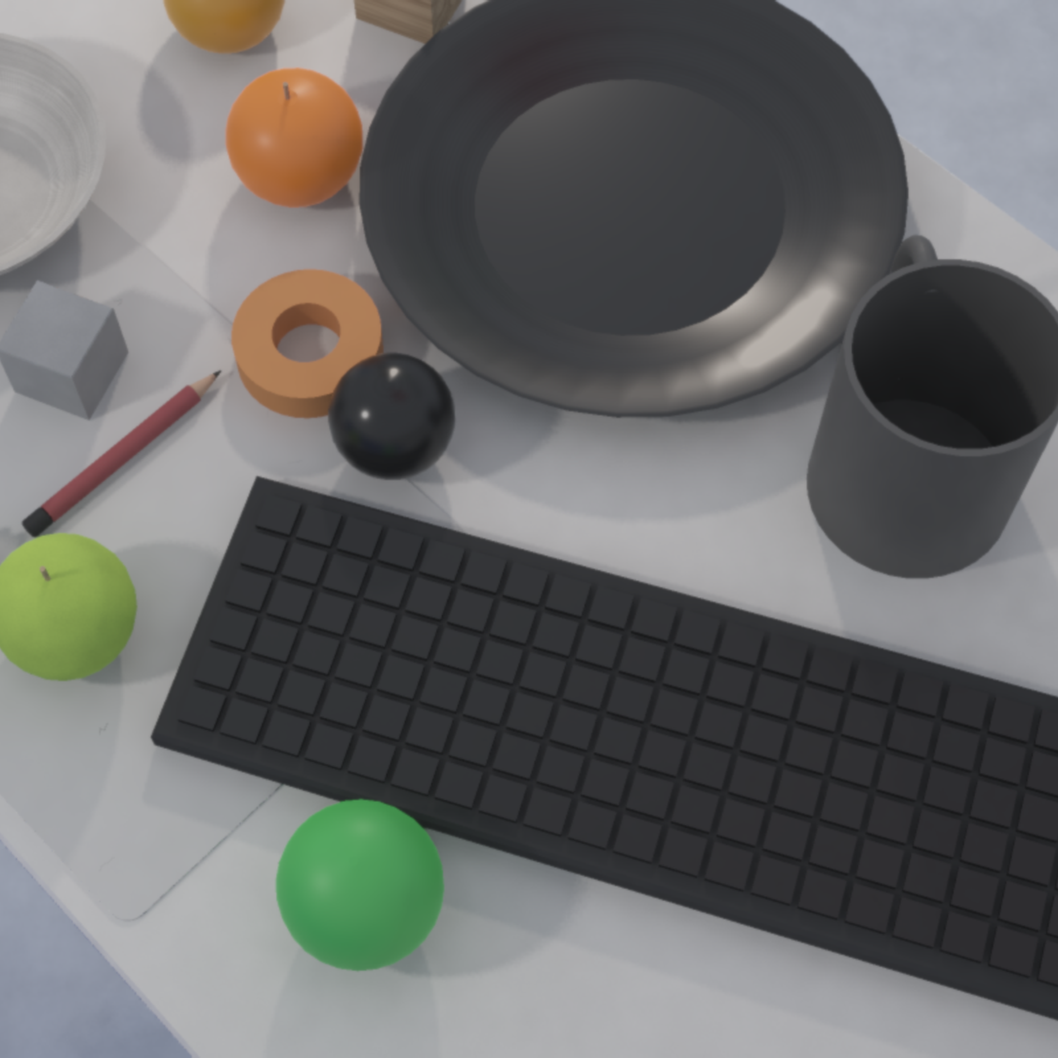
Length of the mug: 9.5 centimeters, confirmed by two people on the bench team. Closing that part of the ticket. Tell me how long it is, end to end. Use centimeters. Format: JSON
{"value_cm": 9.5}
